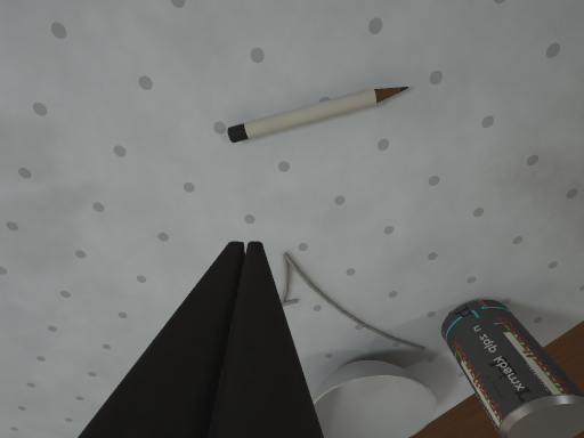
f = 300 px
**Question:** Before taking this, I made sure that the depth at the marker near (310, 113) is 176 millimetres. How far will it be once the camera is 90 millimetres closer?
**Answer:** 86 millimetres

